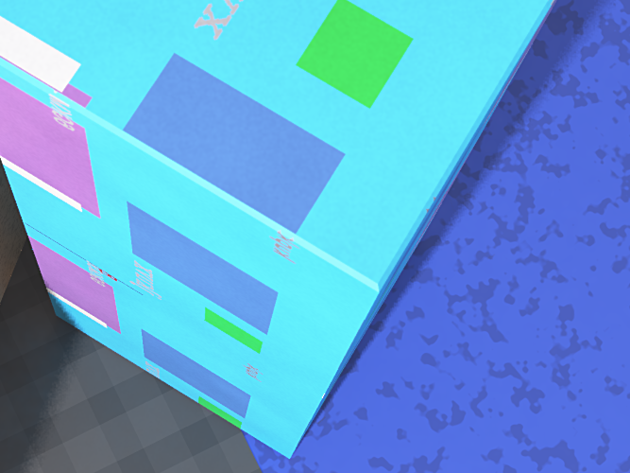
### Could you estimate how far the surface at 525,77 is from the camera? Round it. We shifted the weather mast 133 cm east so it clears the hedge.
Around 46 cm.

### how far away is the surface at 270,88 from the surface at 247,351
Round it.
Around 10 cm.

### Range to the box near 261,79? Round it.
Around 24 cm.

